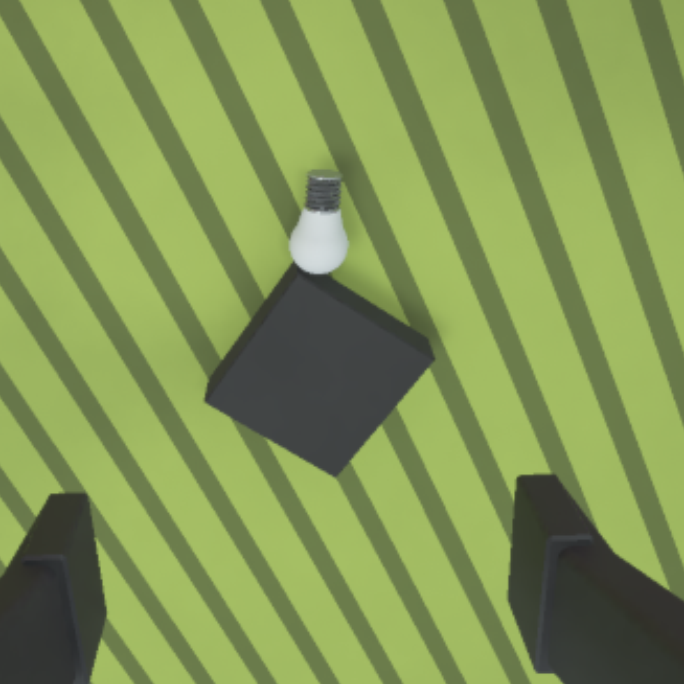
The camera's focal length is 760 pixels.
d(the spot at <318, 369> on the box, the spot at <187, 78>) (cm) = 12.5
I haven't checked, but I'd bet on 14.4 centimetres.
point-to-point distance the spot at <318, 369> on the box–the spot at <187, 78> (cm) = 12.5
